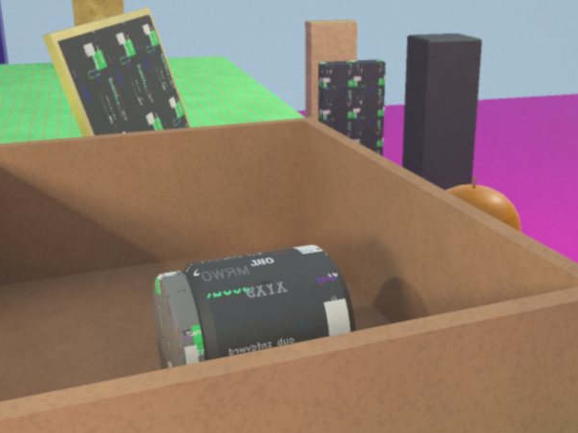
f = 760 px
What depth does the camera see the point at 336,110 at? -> 208.2 centimetres.
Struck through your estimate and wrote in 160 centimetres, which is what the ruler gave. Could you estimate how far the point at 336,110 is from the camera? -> 160 centimetres.
